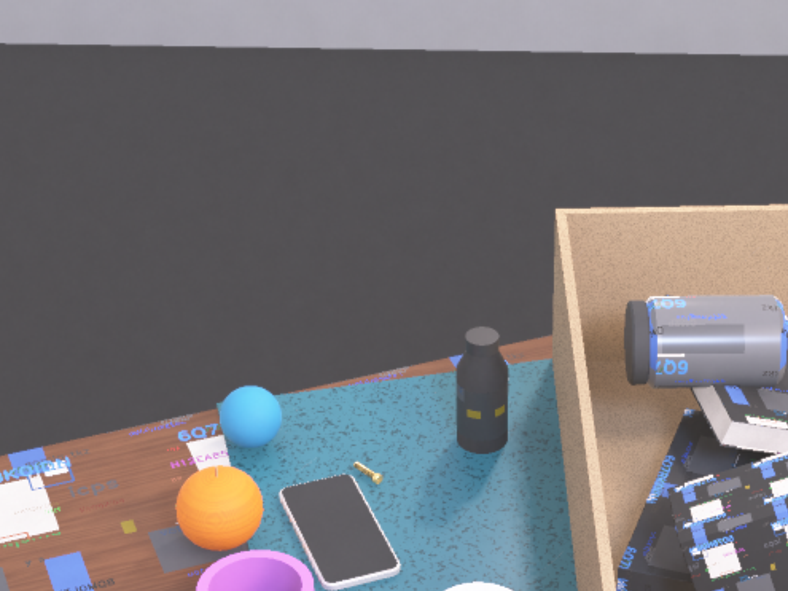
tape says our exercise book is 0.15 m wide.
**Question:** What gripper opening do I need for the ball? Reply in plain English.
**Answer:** Somewhere near 0.05 m.

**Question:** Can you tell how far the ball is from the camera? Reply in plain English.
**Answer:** It's roughly 1.89 m from the lens.

